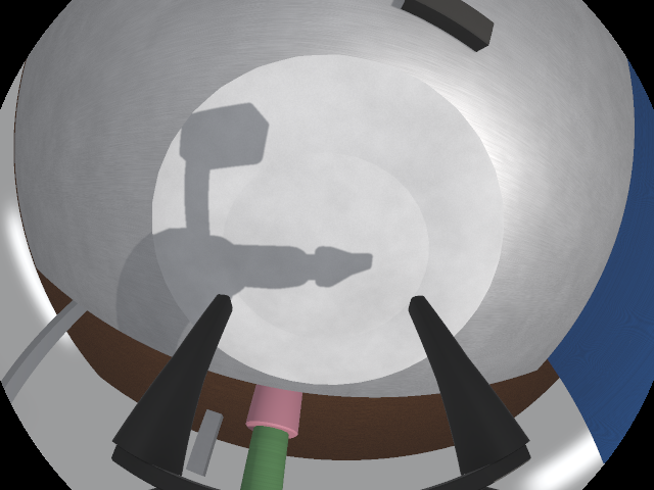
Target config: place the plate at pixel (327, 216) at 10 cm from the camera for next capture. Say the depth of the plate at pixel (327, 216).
13.3 cm, roughly.
